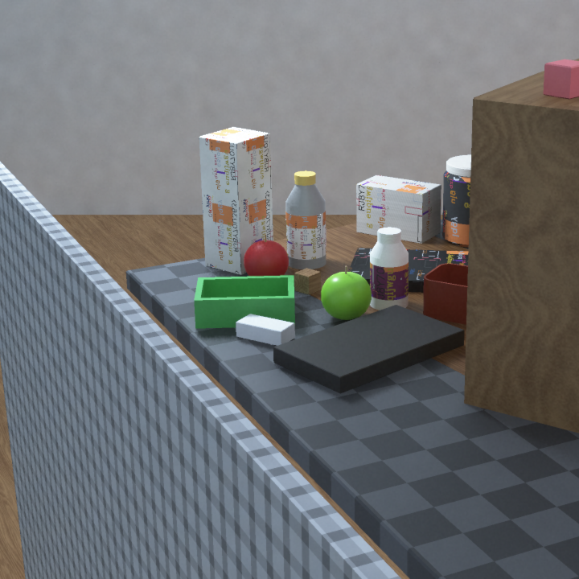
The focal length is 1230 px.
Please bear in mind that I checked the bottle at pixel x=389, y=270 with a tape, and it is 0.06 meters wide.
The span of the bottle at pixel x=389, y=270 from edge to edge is 0.06 meters.
